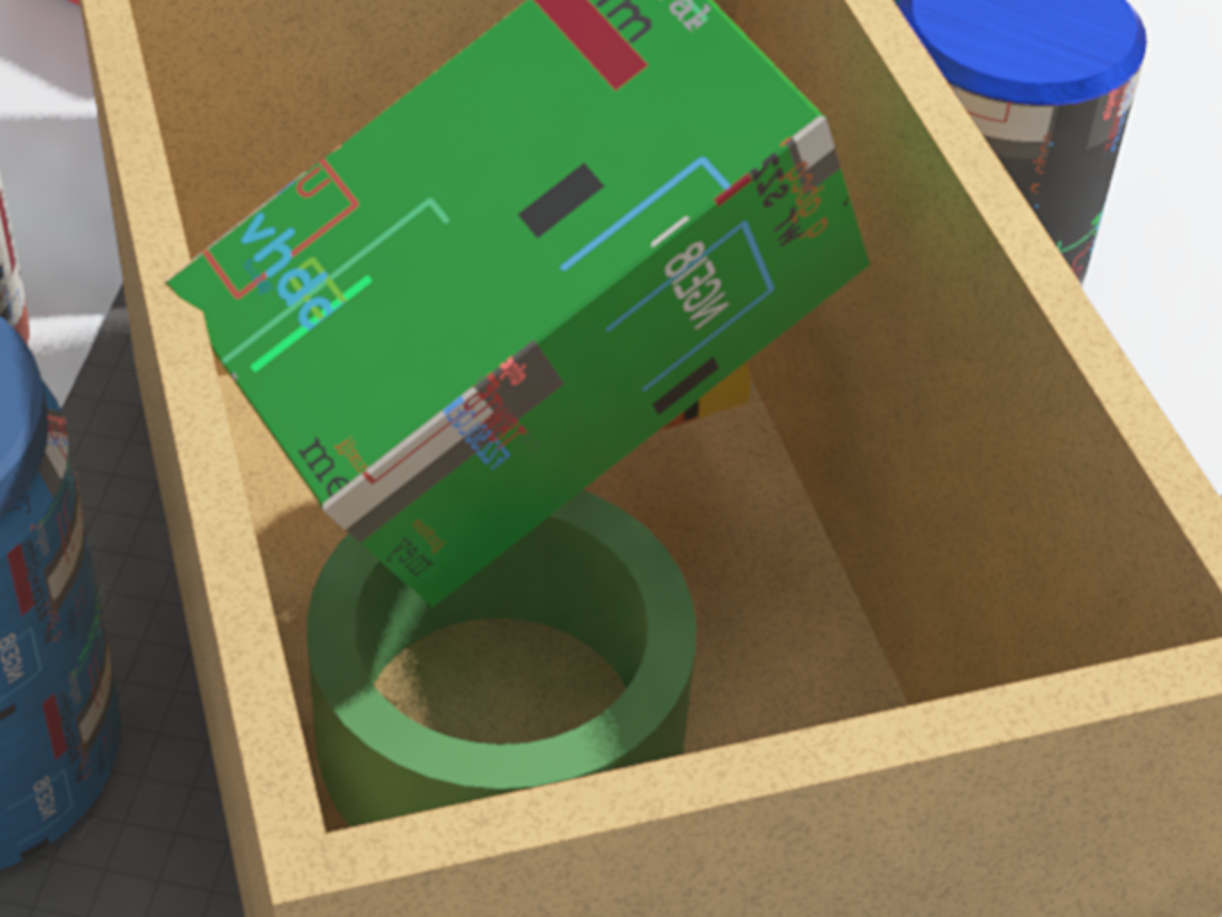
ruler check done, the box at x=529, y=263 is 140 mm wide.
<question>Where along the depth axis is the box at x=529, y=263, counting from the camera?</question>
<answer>486 mm</answer>
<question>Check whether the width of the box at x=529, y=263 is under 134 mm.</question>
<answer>No</answer>
